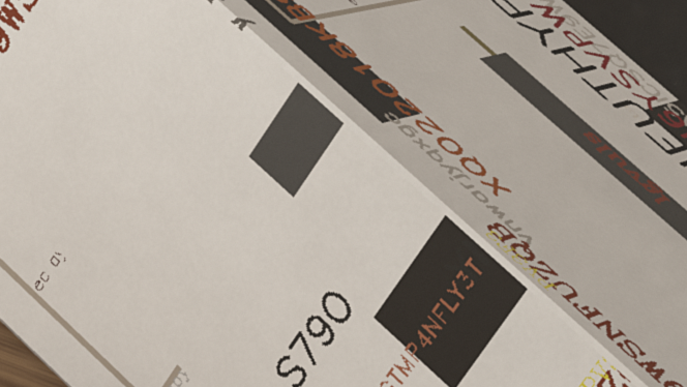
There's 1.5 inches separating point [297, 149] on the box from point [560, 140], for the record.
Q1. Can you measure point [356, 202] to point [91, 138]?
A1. 1.3 inches

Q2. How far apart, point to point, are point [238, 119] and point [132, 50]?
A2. 0.6 inches

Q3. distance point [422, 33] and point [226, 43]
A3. 1.3 inches

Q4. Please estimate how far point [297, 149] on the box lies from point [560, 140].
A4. 1.5 inches

